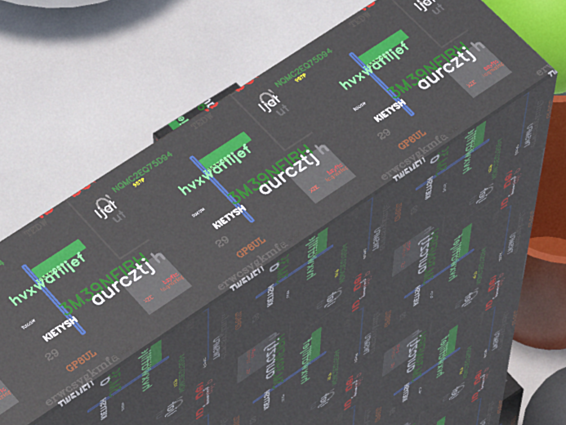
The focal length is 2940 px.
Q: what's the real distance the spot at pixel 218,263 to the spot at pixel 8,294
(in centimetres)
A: Roughly 5.9 centimeters.
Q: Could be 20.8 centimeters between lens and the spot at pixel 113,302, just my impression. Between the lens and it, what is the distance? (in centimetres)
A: Around 80.9 centimeters.
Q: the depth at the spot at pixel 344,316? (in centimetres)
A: I'd say 87.6 centimeters.
